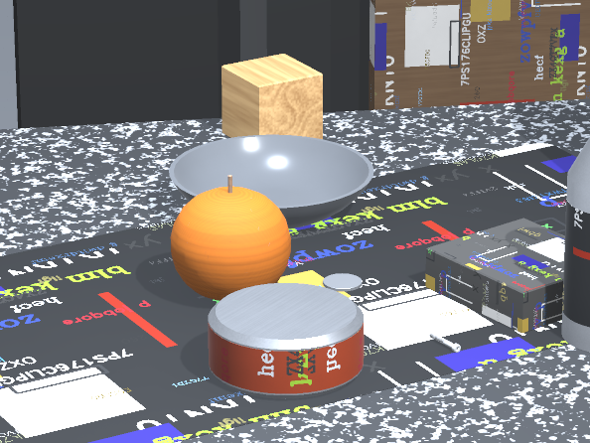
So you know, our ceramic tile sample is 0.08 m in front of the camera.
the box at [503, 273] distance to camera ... 1.71 m
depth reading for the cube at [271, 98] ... 1.94 m
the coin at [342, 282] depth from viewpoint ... 1.76 m
